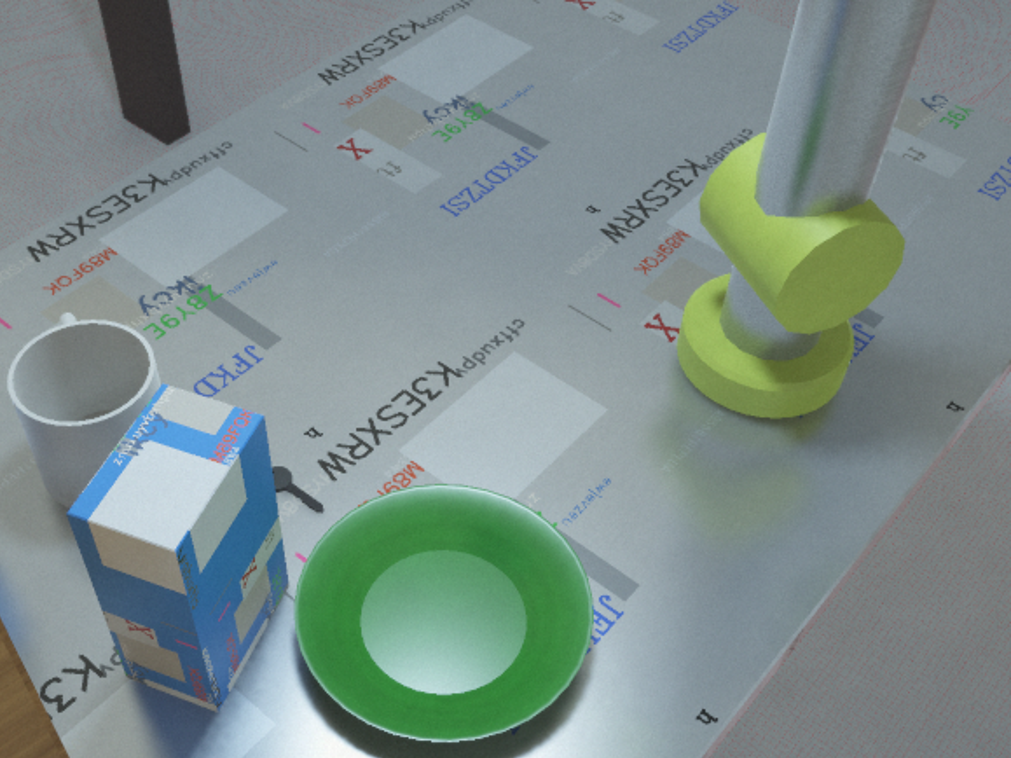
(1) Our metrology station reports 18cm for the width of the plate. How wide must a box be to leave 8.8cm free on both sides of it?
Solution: 35.6cm.
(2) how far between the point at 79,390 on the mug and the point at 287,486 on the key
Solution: Around 15.9cm.
